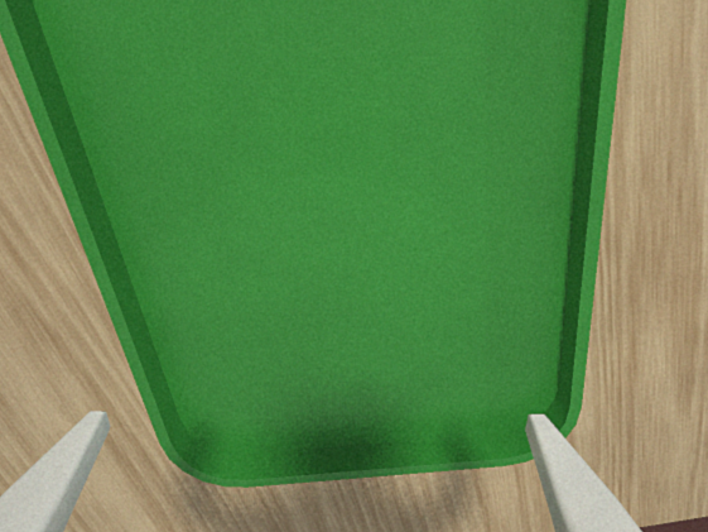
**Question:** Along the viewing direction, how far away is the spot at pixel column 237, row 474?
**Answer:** The distance from the camera to the spot at pixel column 237, row 474 is 29.6 cm.

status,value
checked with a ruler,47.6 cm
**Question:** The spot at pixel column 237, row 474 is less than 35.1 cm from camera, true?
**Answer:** no

